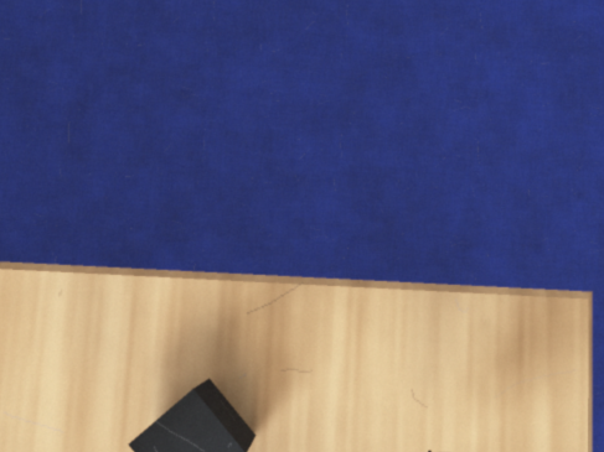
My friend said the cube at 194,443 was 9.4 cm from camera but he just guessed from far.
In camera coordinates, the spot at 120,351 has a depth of 15 cm.
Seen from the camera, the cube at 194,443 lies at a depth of 12.8 cm.
